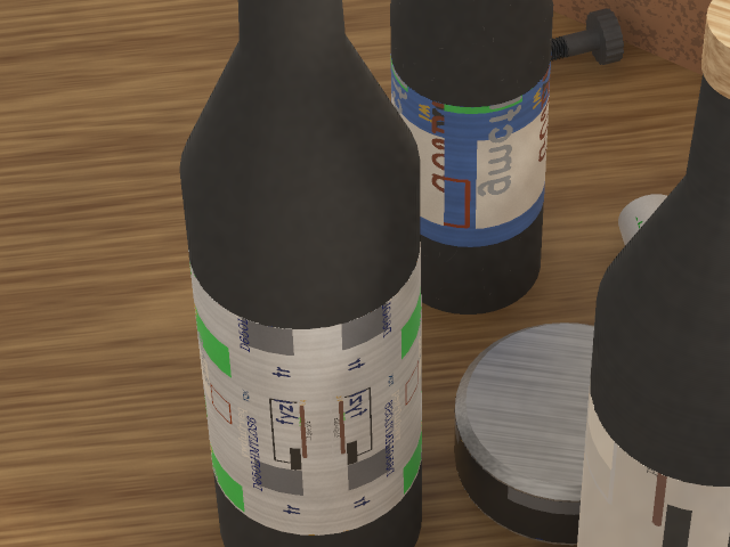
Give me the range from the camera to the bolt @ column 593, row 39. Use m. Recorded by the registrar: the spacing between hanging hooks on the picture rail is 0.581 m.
The depth of the bolt @ column 593, row 39 is 1.035 m.
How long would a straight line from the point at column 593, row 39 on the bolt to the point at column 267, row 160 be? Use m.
Measured in 3D, the distance from the point at column 593, row 39 on the bolt to the point at column 267, row 160 is 0.358 m.
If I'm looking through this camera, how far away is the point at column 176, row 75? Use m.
Relative to the camera, the point at column 176, row 75 sits at a depth of 1.048 m.
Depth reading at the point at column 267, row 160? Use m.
The depth of the point at column 267, row 160 is 0.709 m.
